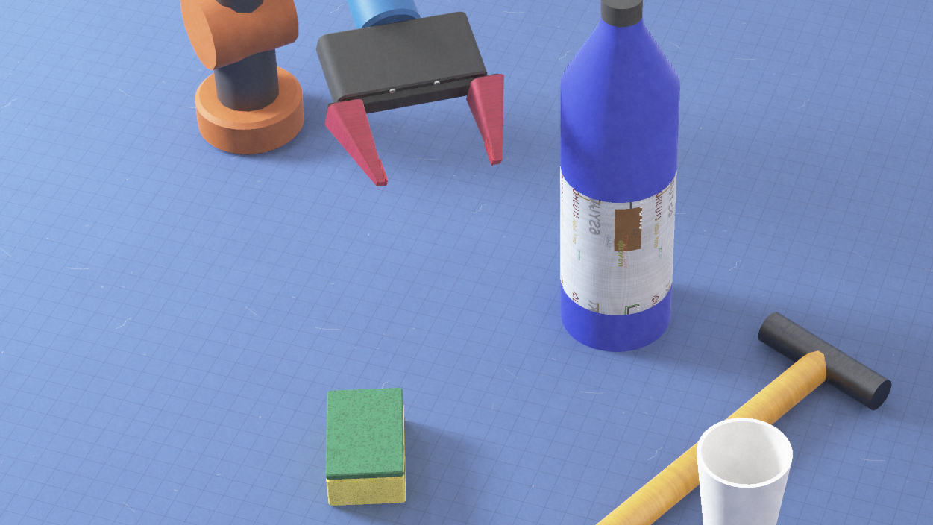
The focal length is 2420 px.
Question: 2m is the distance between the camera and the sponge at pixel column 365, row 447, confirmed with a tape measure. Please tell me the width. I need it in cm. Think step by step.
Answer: Distance = 200.0 cm (from the question)
Edge pixels: (326, 447), (404, 446)
Size in the image = sqrt((404 - 326)^2 + (447 - 446)^2) = 78 px
Physical size = distance * size in the image / focal length = 200.0 * 78 / 2420 = 6.4 cm
